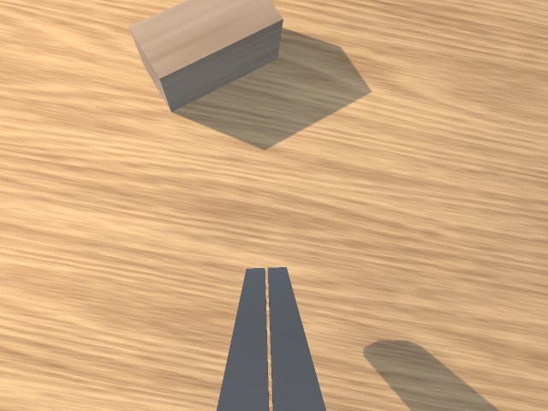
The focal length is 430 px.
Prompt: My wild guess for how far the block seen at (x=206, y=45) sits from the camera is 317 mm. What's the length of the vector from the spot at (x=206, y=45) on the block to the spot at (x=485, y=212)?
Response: 121 mm.

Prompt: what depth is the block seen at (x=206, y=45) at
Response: 148 mm.

